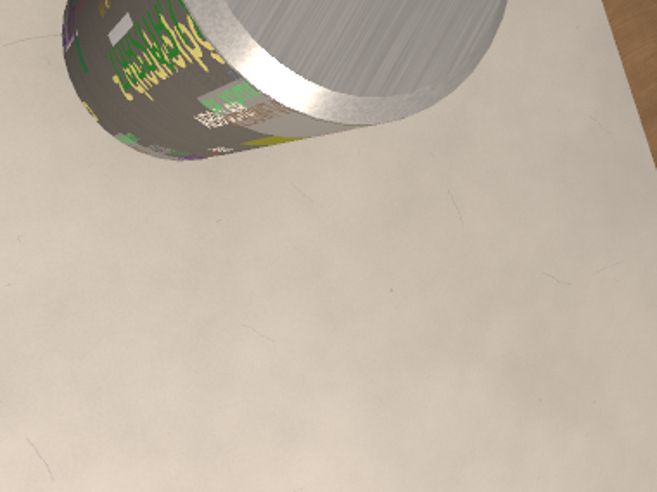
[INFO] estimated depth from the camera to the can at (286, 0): 12.3 centimetres
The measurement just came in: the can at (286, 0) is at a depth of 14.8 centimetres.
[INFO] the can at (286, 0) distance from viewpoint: 14.8 centimetres
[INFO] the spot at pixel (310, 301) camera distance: 31.5 centimetres
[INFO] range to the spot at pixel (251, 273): 30.4 centimetres
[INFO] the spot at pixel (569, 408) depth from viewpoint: 37.7 centimetres
